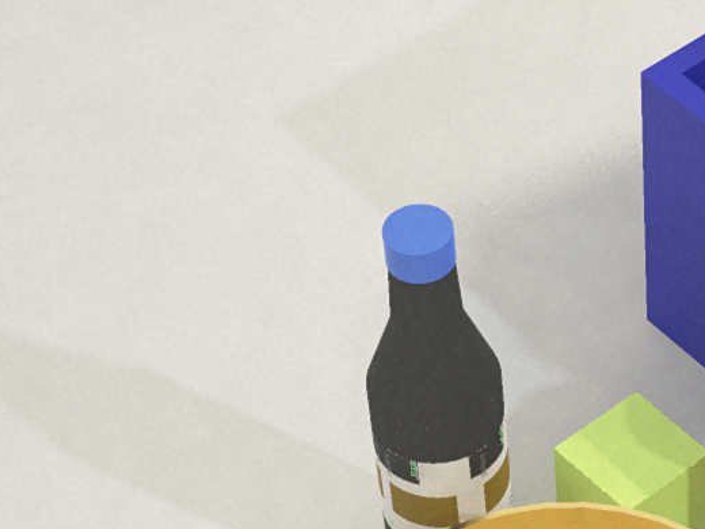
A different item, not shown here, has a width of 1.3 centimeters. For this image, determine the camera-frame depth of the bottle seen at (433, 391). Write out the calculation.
Real span ≈ 5.9 cm
Opposite edges: (366, 388), (500, 371)
Apparent span = √((500 − 366)² + (388 − 371)²) = 135 px
Focal length ≈ 2960 px
Distance from the camera = focal length × real span ÷ apparent span = 2960 × 5.9 ÷ 135 = 129.4 cm
